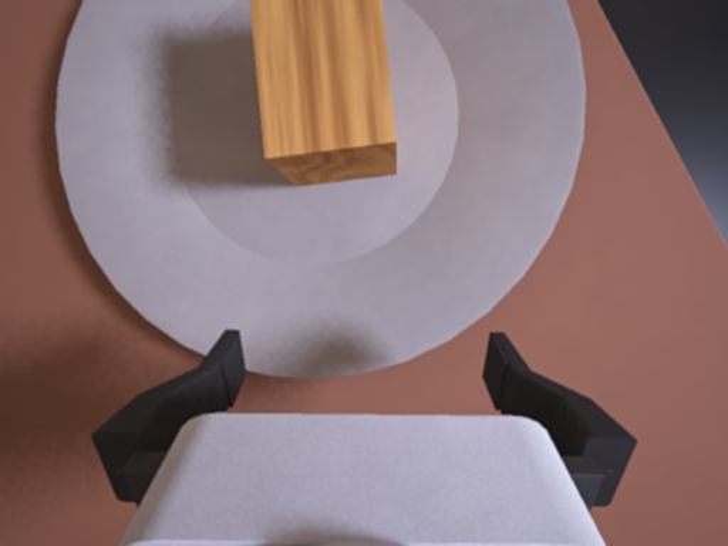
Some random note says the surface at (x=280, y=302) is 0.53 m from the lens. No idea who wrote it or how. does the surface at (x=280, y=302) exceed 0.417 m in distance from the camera No
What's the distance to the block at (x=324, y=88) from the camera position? 0.149 m from the camera.
